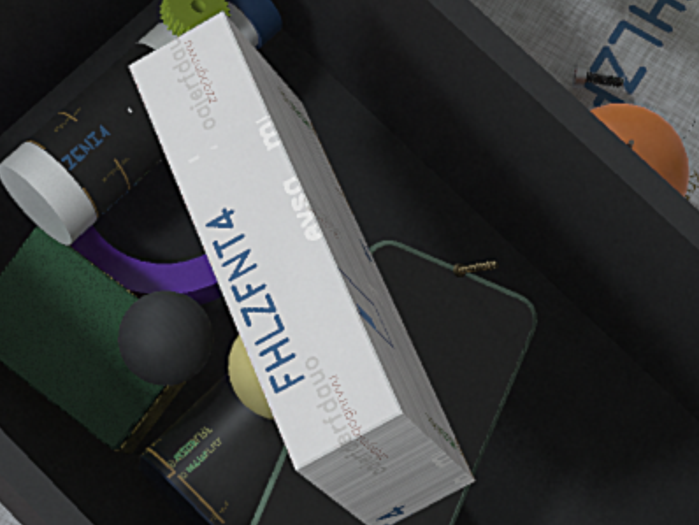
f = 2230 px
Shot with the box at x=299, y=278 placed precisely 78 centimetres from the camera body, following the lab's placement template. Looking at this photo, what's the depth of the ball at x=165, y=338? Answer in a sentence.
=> The distance from the camera to the ball at x=165, y=338 is 90.7 centimetres.
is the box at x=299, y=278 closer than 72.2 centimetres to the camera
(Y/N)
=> N.
